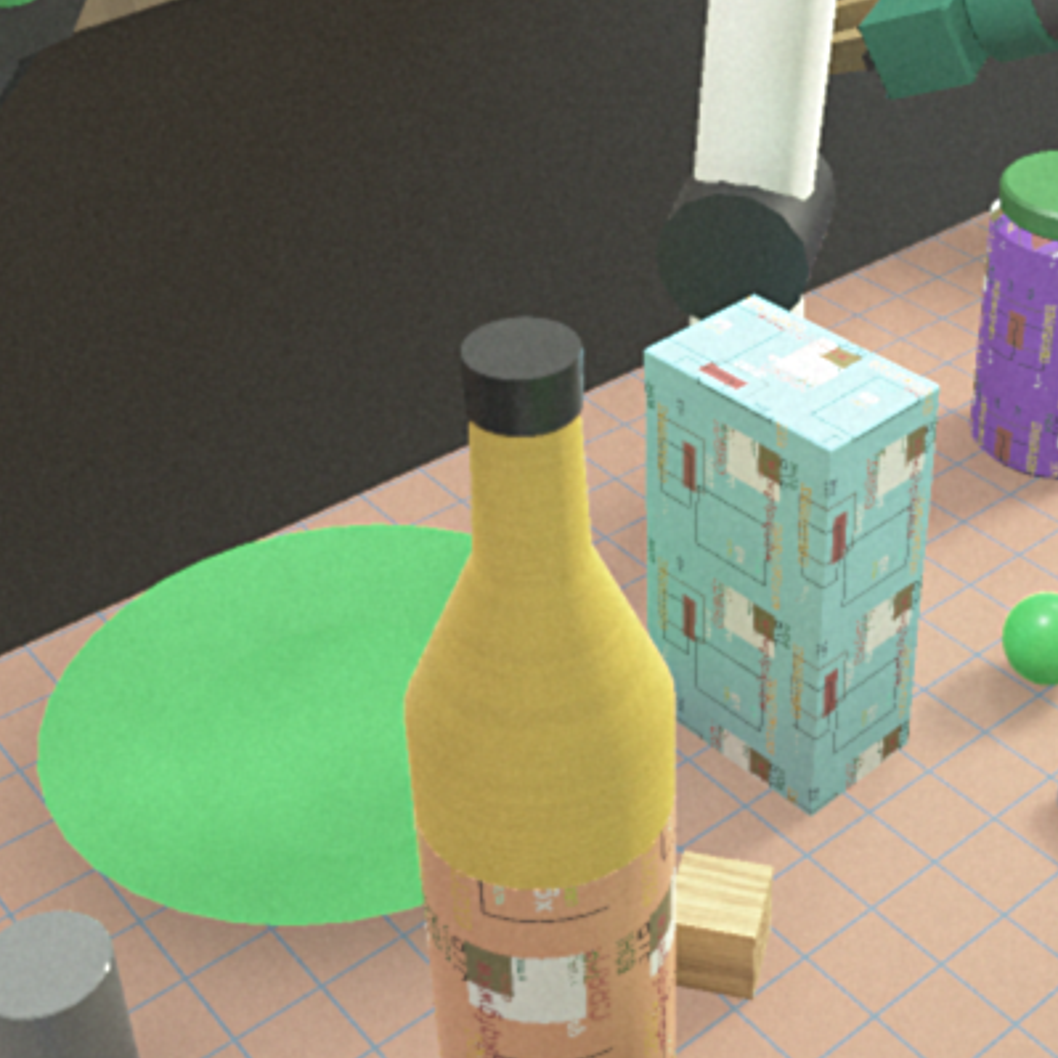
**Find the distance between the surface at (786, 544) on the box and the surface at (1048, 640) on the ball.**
16 centimetres.

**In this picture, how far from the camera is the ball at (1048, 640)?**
77.5 centimetres.

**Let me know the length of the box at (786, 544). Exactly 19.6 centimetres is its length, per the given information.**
19.6 centimetres.

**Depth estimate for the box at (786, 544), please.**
67.7 centimetres.

